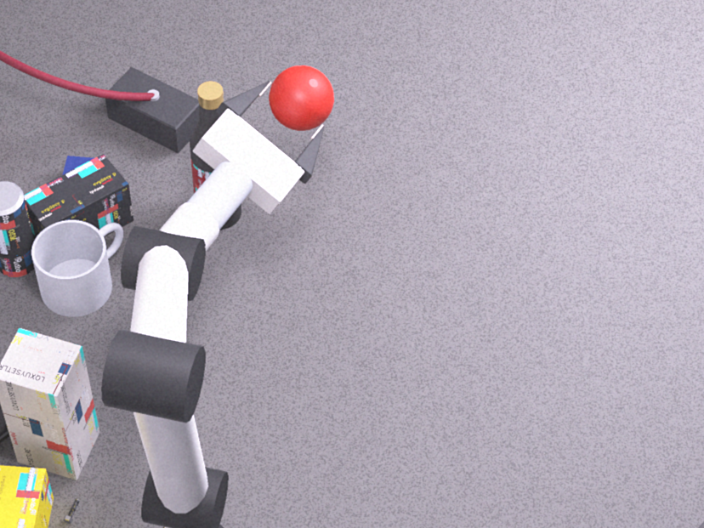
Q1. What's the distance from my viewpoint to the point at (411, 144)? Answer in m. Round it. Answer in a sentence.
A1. That's 2.1 metres.

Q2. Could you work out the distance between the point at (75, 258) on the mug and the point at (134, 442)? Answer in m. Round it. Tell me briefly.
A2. Around 0.3 metres.

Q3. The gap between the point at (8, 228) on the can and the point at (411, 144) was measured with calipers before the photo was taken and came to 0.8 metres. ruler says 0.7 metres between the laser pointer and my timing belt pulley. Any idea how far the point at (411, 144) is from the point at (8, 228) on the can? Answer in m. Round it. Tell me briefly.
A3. Based on your figure, 0.8 metres.

